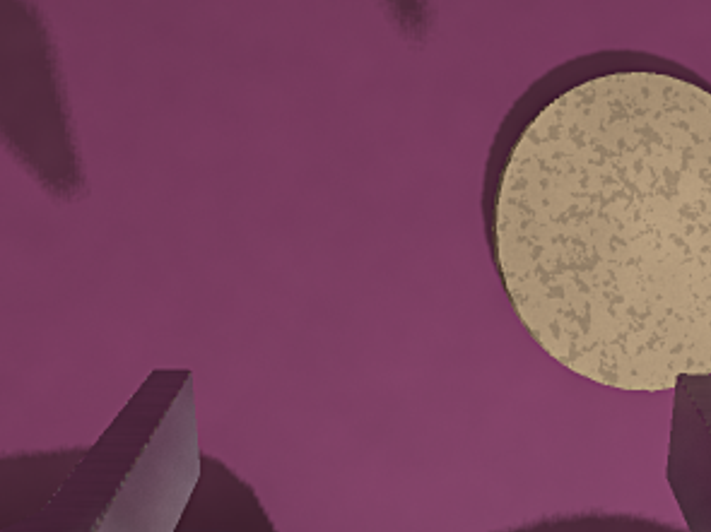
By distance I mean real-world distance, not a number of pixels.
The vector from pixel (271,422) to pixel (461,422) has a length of 0.049 m.
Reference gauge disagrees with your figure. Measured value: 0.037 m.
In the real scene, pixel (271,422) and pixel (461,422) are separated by 0.037 m, point to point.
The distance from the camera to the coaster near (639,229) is 0.152 m.
